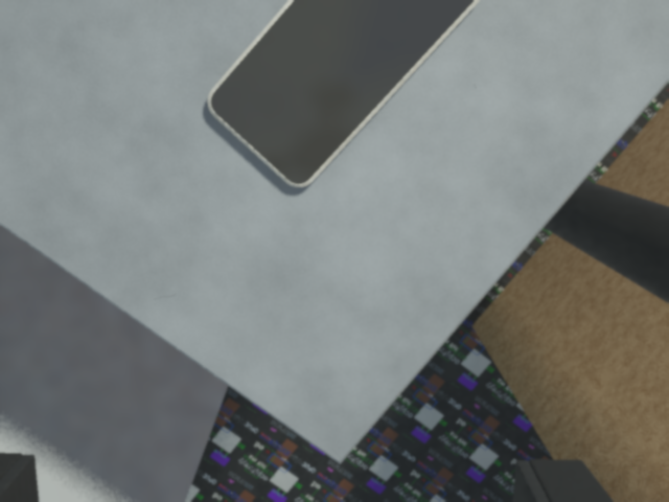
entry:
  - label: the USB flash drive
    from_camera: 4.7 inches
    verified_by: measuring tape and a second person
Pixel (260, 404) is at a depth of 15.9 inches.
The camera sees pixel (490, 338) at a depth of 49.2 inches.
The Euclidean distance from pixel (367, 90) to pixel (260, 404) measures 7.7 inches.
